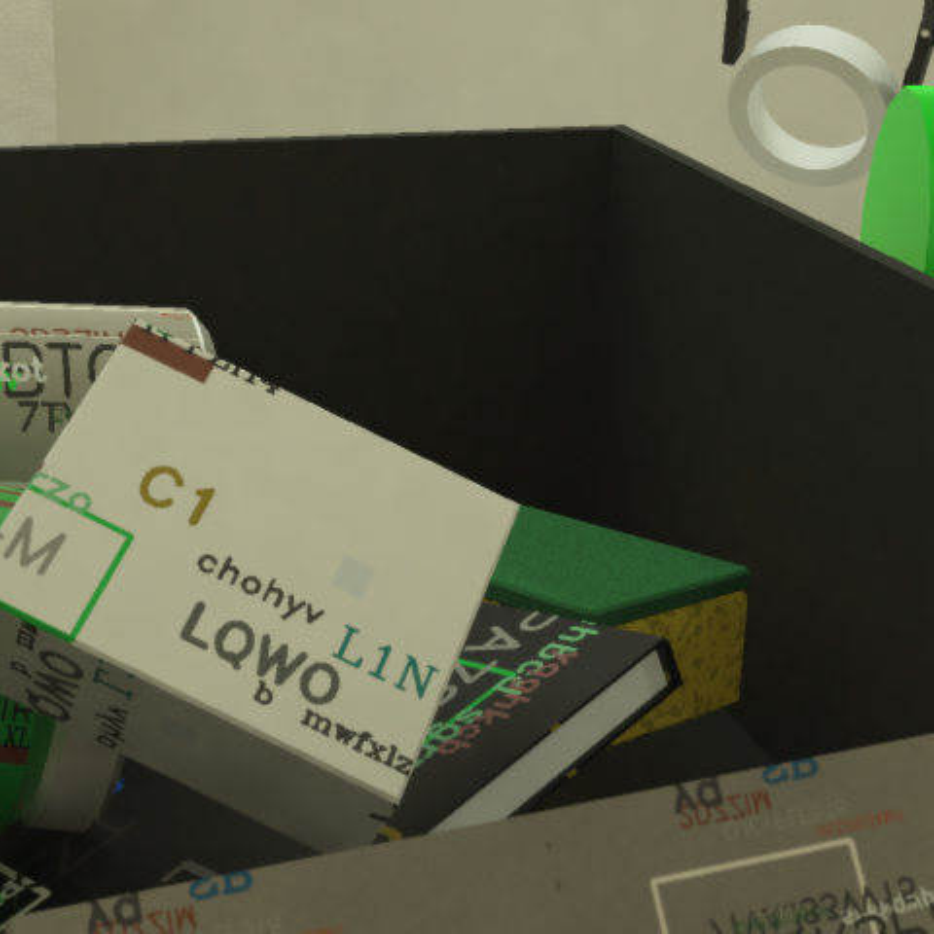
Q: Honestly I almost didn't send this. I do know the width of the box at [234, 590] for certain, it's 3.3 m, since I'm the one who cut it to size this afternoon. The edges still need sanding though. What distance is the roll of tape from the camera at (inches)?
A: Its depth is about 41.7 inches.
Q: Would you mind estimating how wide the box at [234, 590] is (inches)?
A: About 3.3 inches, going by the photo. Is 3.3 m a typo?
